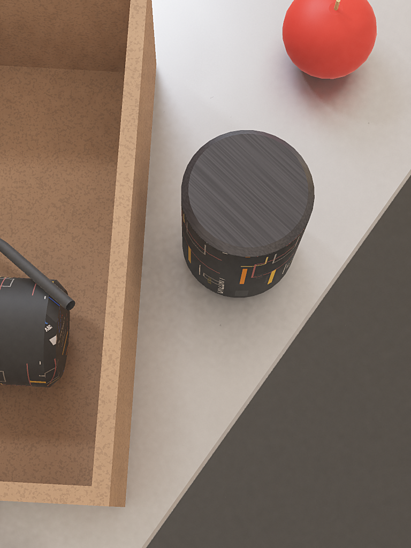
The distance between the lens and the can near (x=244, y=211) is 51 cm.
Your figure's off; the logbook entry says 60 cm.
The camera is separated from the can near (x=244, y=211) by 60 cm.
